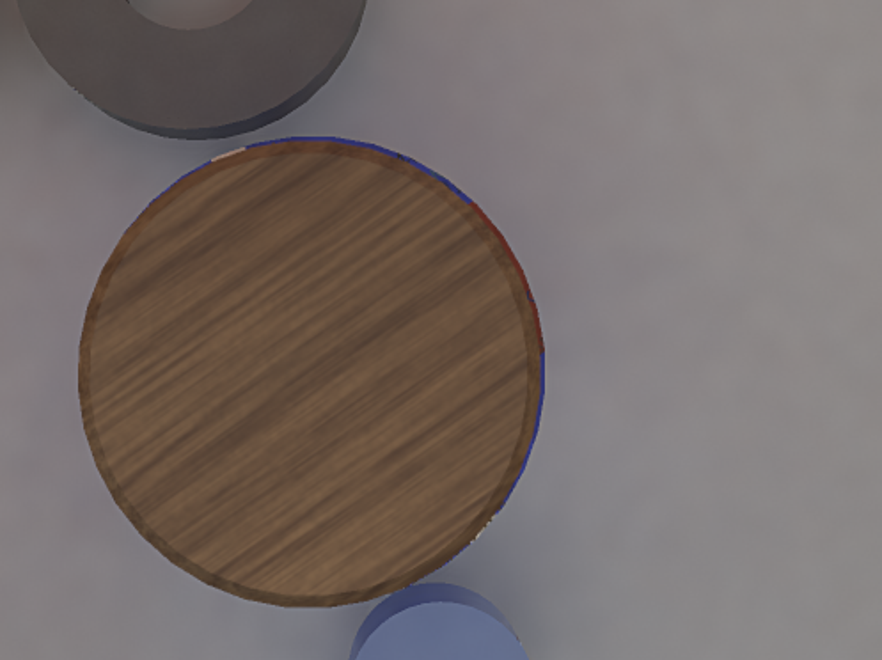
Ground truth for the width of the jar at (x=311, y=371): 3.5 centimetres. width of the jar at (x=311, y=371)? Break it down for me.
True span = 3.5 cm, as given
Answer: 3.5 cm
